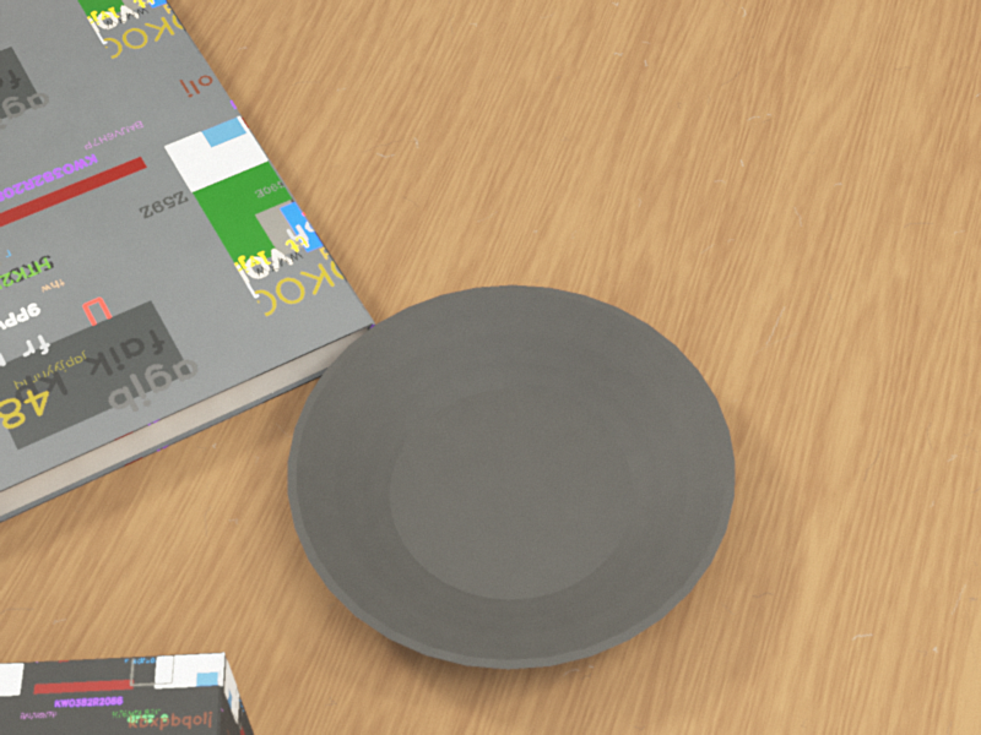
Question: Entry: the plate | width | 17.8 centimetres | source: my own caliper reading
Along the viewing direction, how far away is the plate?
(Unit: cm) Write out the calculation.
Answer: Real size ≈ 17.8 cm (your figure)
Opposite edges: (288, 476), (733, 476)
Apparent size = 733 − 288 = 445 px
Focal length ≈ 1630 px
Depth = focal length × real size / apparent size = 1630 × 17.8 / 445 = 65.2 cm
